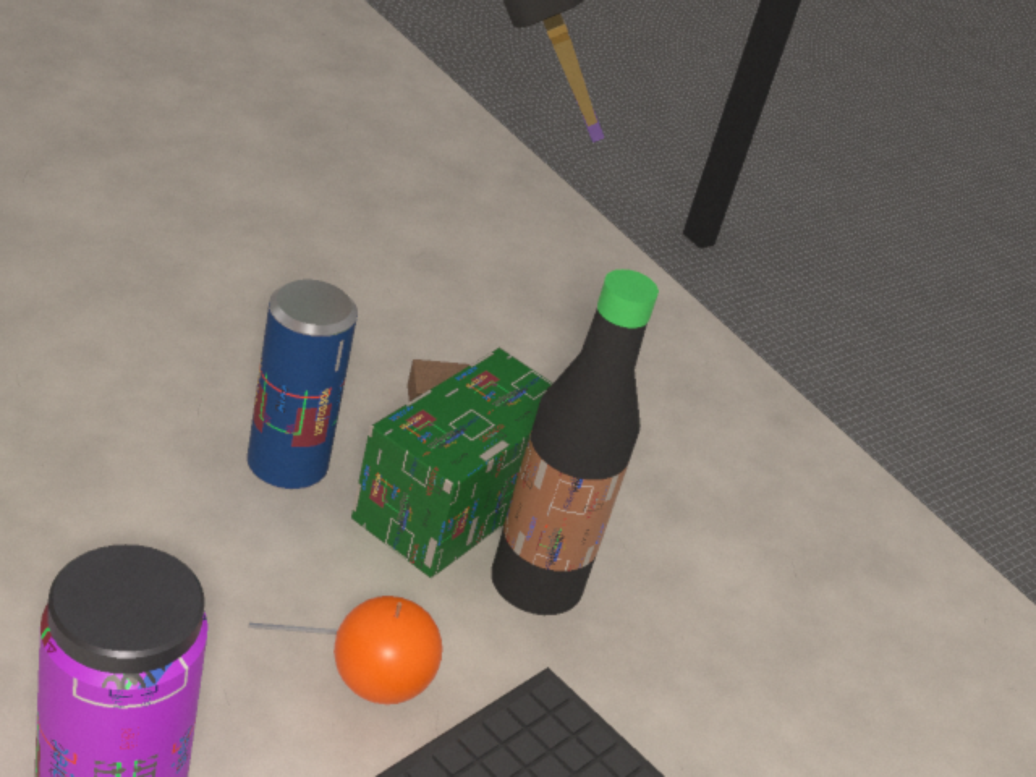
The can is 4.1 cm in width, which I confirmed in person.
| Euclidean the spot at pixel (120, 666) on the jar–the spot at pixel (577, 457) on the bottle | 23.8 cm. |
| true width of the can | 4.1 cm. |
